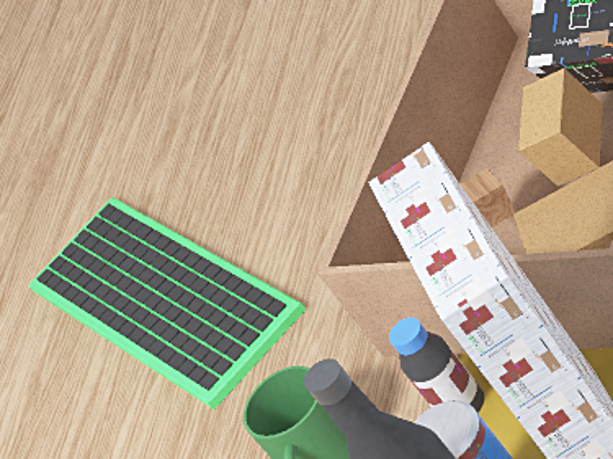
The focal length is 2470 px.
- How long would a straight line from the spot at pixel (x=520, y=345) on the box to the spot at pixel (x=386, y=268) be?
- 34 cm.
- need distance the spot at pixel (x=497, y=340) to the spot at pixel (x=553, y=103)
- 44 cm.
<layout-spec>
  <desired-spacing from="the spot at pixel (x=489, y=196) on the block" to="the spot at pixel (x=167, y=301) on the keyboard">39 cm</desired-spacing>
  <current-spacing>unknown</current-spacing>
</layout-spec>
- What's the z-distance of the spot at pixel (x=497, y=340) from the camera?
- 180 cm.
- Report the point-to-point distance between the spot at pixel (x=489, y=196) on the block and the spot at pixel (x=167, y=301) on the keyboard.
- 40 cm.
